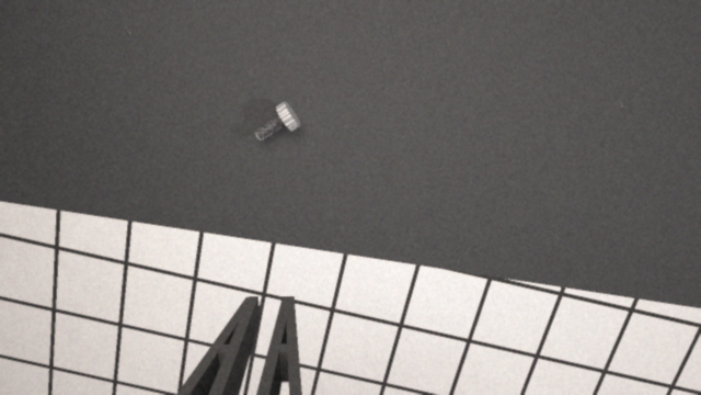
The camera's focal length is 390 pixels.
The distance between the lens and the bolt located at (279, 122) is 0.257 m.
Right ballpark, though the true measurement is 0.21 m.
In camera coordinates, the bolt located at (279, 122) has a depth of 0.21 m.
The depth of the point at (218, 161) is 0.227 m.
